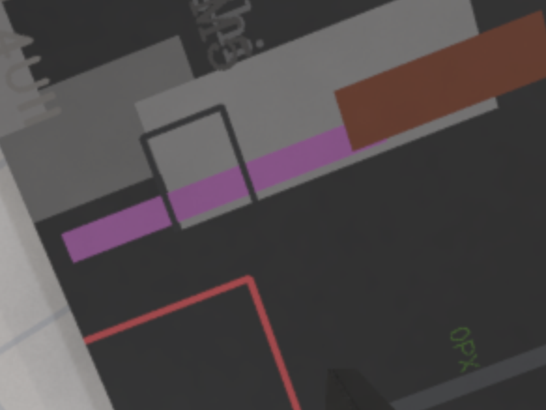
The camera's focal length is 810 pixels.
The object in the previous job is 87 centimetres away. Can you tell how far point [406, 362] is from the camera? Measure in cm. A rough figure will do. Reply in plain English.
19 centimetres.
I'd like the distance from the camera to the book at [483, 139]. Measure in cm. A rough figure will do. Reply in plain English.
Estimated at 19 centimetres.
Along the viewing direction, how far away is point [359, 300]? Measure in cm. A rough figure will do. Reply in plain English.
About 19 centimetres from the camera.
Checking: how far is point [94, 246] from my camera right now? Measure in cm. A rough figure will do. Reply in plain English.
The depth is 17 centimetres.
